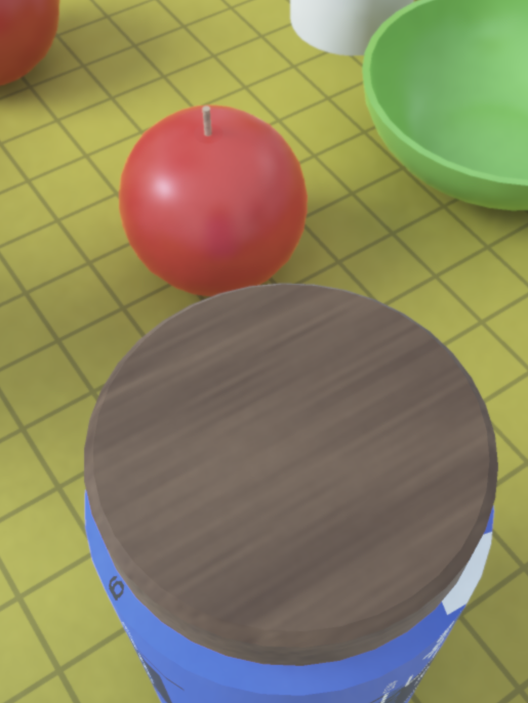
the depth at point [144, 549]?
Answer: About 13.7 cm.
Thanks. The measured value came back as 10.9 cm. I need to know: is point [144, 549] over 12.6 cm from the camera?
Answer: No.
